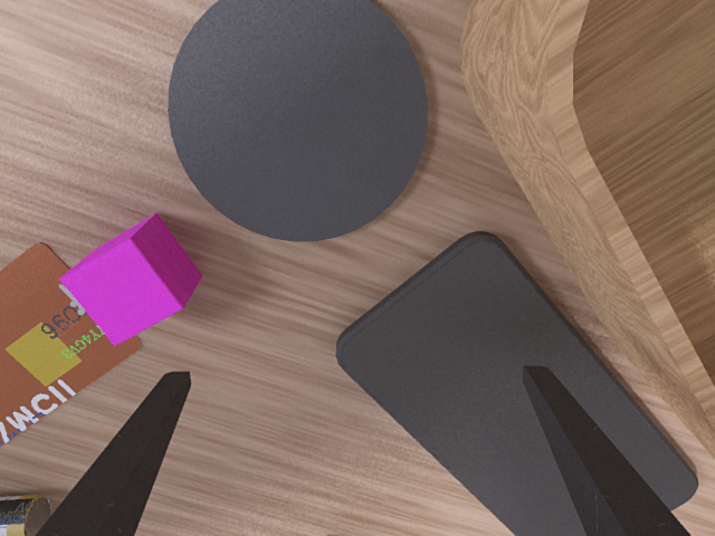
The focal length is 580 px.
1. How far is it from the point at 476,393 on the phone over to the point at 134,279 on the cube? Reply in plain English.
Taking depth into account, the point at 476,393 on the phone and the point at 134,279 on the cube are 13.4 cm apart.
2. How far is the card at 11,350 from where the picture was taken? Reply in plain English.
The distance between the lens and the card at 11,350 is 22.6 cm.
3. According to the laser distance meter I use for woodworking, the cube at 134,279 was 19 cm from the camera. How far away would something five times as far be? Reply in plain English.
That would be 95 cm.
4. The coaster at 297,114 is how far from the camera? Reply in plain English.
Seen from the camera, the coaster at 297,114 lies at a depth of 19.5 cm.
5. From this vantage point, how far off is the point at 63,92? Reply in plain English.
The distance between the lens and the point at 63,92 is 19.5 cm.
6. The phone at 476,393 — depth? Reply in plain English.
Measured from the camera, the phone at 476,393 is 23.3 cm away.
